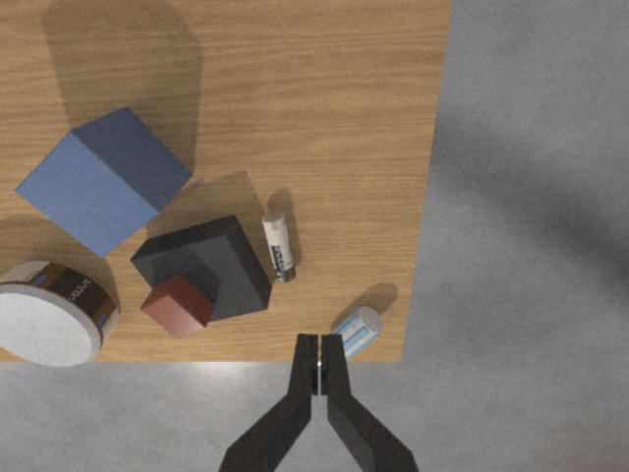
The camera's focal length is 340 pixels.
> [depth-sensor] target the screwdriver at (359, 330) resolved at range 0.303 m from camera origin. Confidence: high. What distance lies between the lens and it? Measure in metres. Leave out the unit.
0.303
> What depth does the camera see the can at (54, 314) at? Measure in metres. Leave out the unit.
0.284
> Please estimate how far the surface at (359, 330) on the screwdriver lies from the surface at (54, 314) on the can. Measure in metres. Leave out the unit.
0.261
